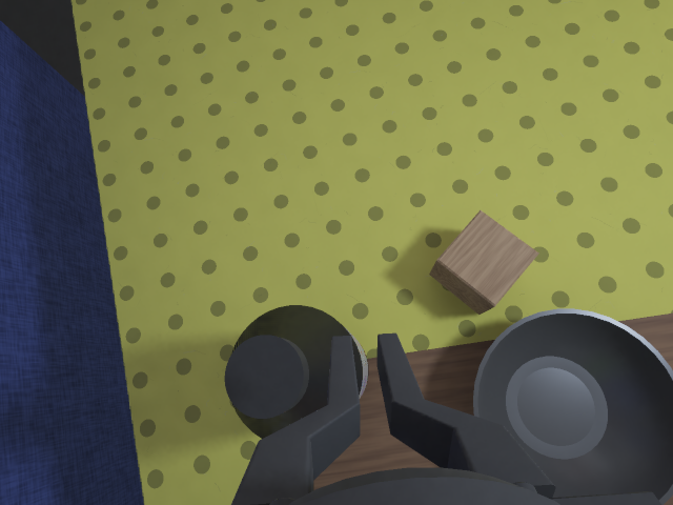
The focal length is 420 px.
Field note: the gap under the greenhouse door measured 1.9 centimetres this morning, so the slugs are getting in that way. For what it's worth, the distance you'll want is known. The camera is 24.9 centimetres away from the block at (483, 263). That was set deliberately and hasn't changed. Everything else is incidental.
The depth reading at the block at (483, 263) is 24.9 centimetres.
